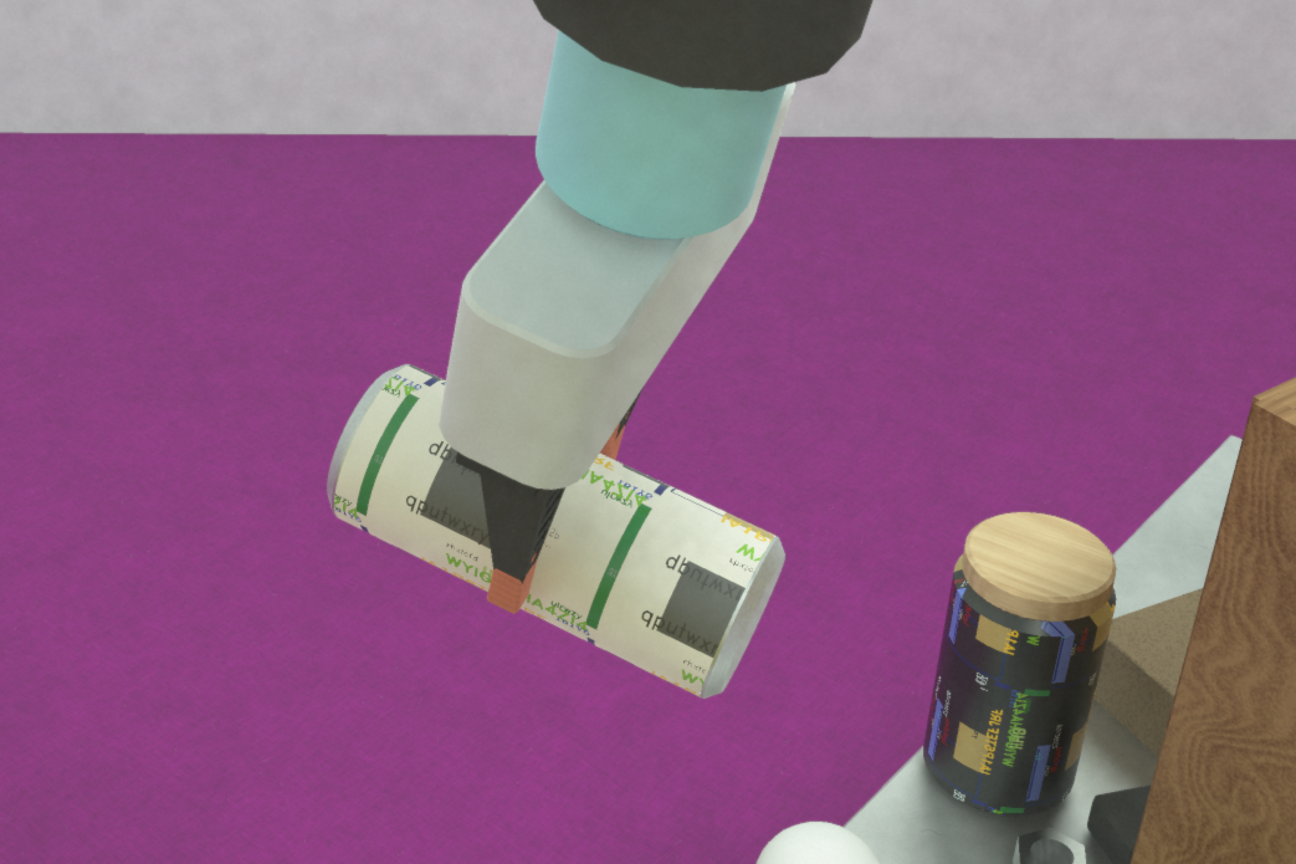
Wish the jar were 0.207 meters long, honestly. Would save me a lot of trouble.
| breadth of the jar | 0.076 meters. |
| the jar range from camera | 0.918 meters. |
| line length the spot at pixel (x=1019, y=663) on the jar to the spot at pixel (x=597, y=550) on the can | 0.443 meters. |
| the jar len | 0.155 meters. |
